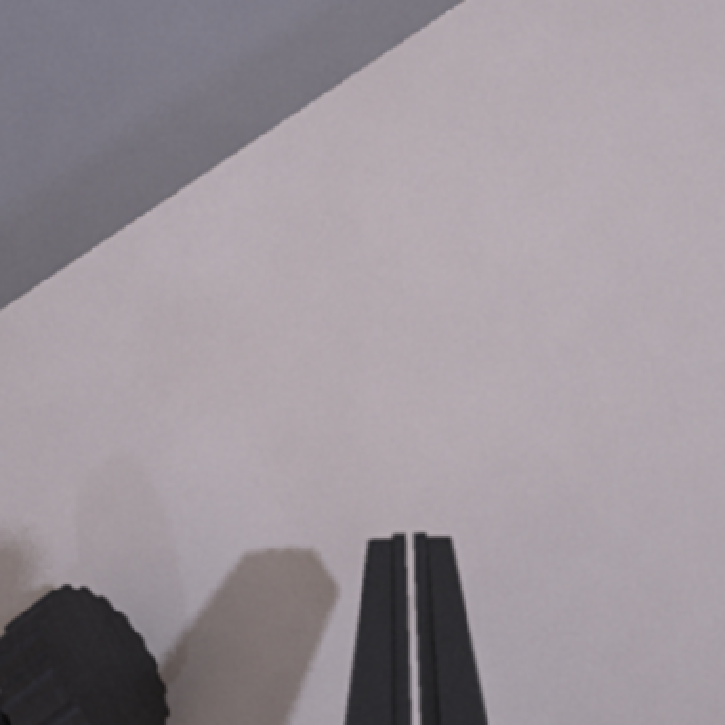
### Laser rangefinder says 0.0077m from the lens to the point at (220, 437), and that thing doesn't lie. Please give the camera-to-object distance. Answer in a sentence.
I think there's been a mix-up: it looks like 0.182m, not 0.0077m.

